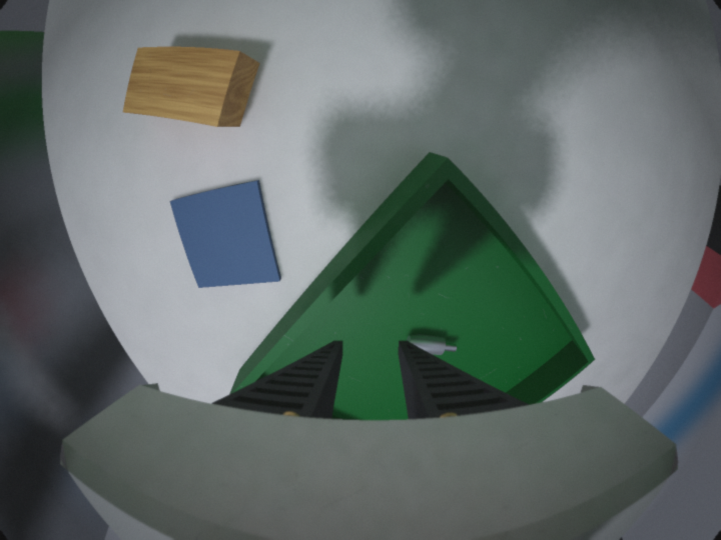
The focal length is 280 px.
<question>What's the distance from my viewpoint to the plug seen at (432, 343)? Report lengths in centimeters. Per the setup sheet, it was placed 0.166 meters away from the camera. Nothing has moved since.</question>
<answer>The depth is 16.6cm.</answer>
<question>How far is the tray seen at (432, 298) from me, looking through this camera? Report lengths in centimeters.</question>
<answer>It's 16.2cm away.</answer>
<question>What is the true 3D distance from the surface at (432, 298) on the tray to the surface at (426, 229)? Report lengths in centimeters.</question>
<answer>4.4cm</answer>
